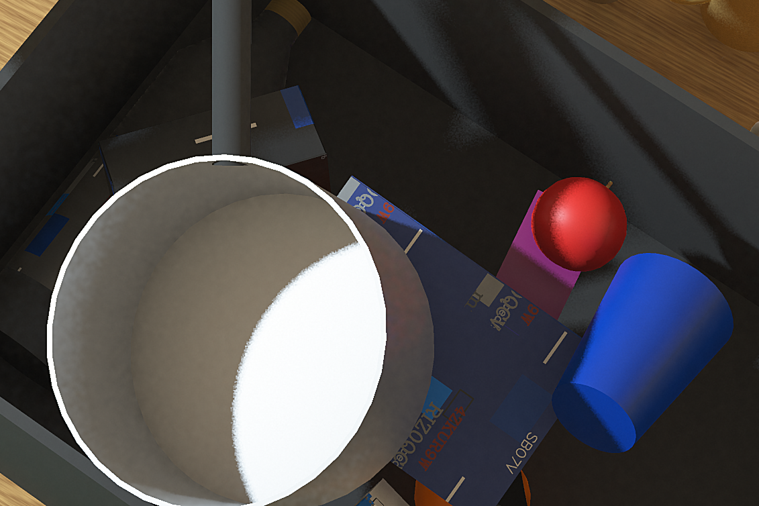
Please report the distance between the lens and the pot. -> 4.6 feet
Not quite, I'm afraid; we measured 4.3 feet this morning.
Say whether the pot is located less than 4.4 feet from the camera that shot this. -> yes
